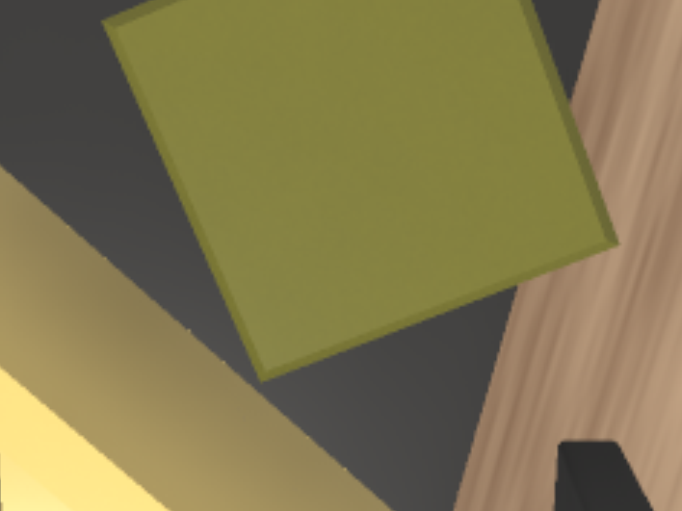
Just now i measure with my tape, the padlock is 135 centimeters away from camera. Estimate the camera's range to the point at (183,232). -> 18.3 centimeters
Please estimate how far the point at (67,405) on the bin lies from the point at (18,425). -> 0.6 centimeters
